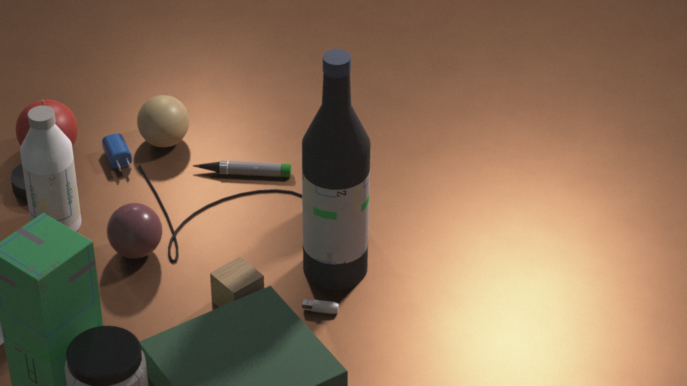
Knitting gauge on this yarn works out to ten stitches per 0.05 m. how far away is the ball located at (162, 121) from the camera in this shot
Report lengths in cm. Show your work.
True size ≈ 6.6 cm
Endpoints: (137, 121), (189, 121)
Size in the image = 189 - 137 = 52 px
Focal length ≈ 1590 px
Distance = focal length × true size / size in the image = 1590 × 6.6 / 52 = 201.8 cm
